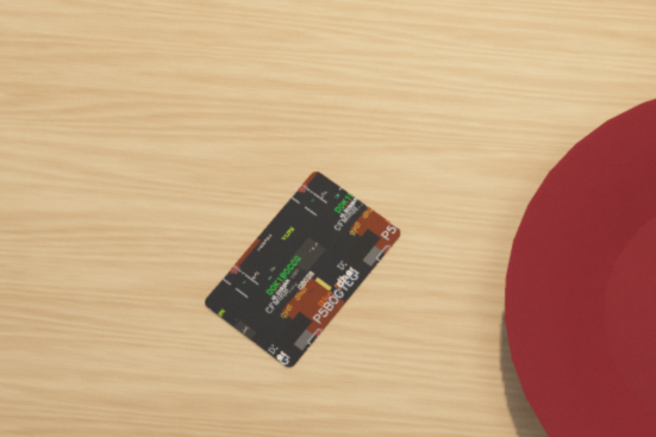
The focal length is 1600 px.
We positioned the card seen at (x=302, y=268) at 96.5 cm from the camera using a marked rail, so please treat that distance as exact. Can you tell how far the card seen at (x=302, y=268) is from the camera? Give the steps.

Distance = 96.5 cm (your figure)
There's nothing to calculate: the depth is 96.5 cm.
